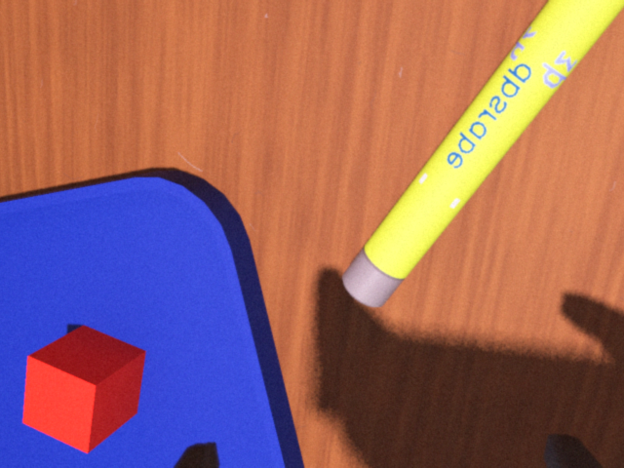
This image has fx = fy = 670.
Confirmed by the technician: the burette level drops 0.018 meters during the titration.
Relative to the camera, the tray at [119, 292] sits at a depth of 0.234 meters.
